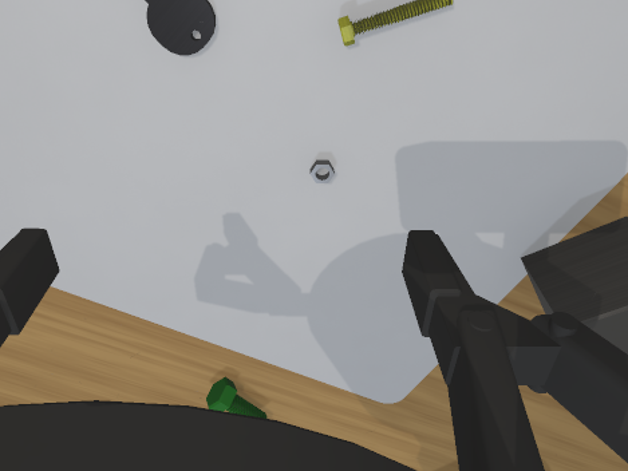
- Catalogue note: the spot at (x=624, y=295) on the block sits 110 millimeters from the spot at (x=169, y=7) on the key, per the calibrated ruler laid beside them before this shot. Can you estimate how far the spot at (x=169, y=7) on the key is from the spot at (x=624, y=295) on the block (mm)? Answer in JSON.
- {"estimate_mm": 110}
